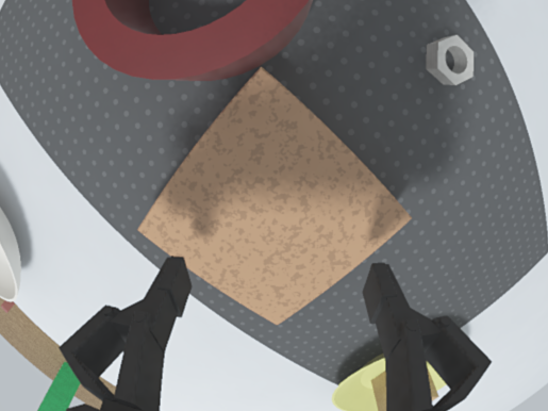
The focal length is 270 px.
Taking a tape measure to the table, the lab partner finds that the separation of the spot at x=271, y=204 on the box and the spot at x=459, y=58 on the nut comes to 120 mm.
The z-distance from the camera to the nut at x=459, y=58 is 97 mm.
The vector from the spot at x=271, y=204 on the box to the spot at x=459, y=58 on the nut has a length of 120 mm.
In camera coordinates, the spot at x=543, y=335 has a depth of 218 mm.
